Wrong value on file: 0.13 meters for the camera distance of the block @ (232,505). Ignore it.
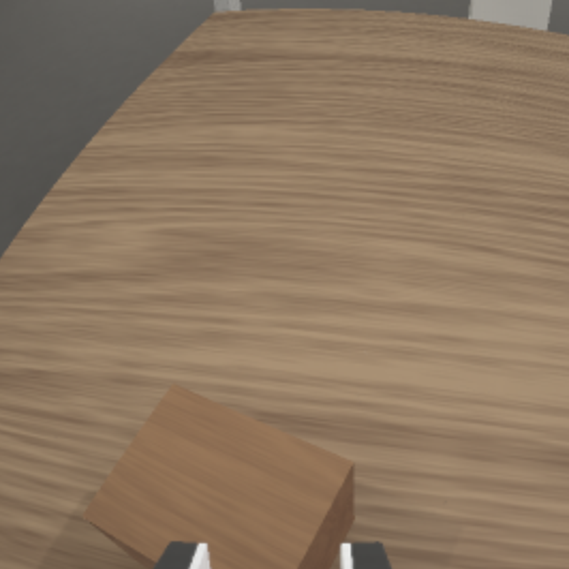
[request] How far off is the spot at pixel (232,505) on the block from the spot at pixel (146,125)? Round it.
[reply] 0.32 meters
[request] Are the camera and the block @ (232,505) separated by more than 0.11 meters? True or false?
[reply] True
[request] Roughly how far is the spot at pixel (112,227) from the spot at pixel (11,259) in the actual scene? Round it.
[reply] 0.07 meters
